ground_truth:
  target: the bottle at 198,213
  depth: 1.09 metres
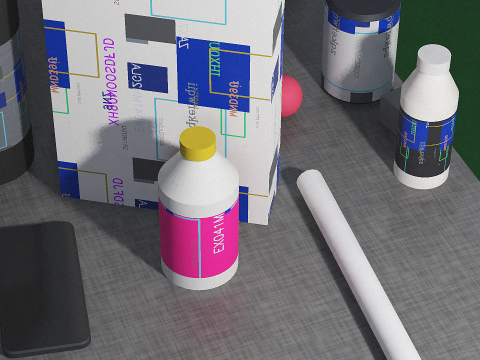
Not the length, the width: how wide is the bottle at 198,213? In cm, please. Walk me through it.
Depth = 109.0 cm (given)
Edges: (159, 208), (238, 208)
Apparent size = 238 − 159 = 79 px
Focal length ≈ 1500 px
Real size = depth × apparent size ÷ focal length = 109.0 × 79 ÷ 1500 = 5.7 cm
